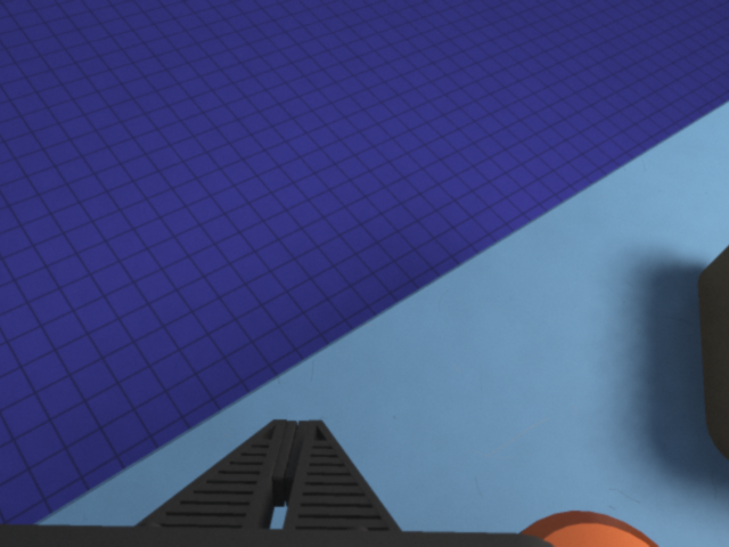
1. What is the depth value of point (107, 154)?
118.6 cm
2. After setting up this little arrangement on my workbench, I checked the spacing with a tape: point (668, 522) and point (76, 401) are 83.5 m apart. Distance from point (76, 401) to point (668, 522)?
I think there's been a mix-up: it looks like 83.5 cm, not 83.5 m.
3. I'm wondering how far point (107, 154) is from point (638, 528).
112.9 cm
